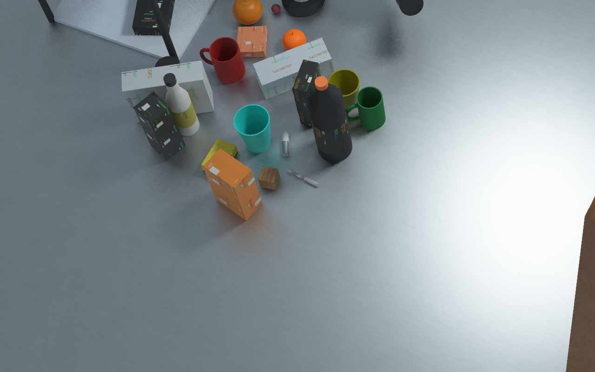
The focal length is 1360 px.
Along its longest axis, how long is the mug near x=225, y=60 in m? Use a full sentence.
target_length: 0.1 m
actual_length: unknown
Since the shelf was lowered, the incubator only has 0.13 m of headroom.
The overall length of the mug near x=225, y=60 works out to 0.12 m.

